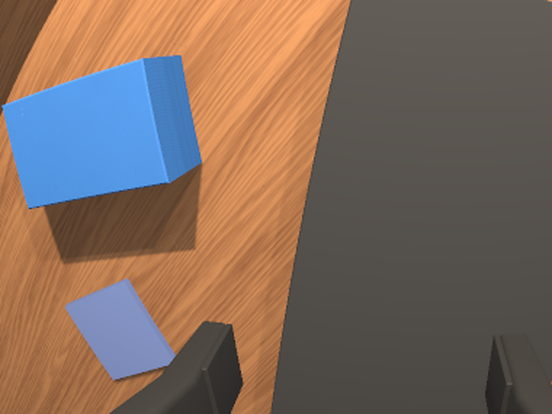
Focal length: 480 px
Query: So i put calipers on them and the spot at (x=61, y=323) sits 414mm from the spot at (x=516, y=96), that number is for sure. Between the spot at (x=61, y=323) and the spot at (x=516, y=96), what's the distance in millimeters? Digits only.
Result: 414
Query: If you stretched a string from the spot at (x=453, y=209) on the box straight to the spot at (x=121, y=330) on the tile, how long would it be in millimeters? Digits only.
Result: 287
